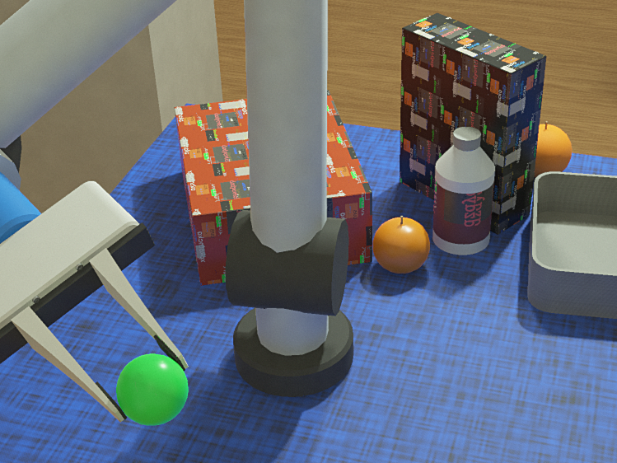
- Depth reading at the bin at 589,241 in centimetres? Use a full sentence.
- Along the camera's viewing axis, the bin at 589,241 is 122.1 centimetres out.
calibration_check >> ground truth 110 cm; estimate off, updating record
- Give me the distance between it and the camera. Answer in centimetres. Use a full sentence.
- The range from the camera to the bin at 589,241 is 110 centimetres.
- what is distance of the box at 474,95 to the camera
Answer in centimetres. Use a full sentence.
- The z-distance from the camera to the box at 474,95 is 105.9 centimetres.
